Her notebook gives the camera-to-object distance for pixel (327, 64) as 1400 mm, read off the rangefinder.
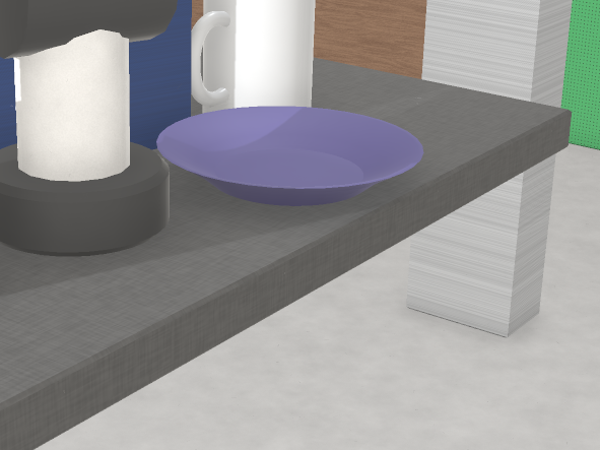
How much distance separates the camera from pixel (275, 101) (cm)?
~117.3cm.
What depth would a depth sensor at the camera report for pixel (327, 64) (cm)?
140cm.
